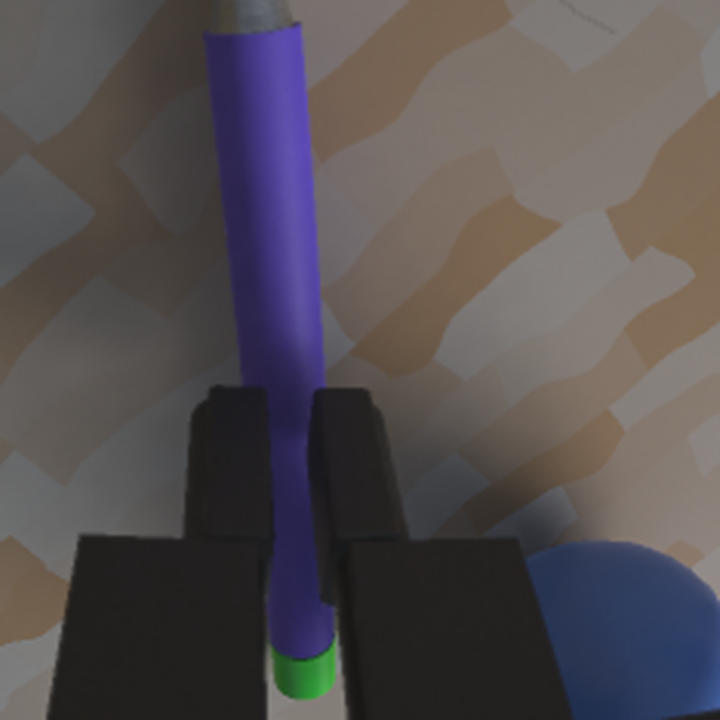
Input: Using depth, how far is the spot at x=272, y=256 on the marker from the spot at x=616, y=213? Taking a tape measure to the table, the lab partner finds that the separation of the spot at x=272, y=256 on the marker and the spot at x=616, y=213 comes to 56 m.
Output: I think there's been a mix-up: it looks like 56 mm, not 56 m.
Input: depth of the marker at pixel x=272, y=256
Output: Its depth is about 106 mm.
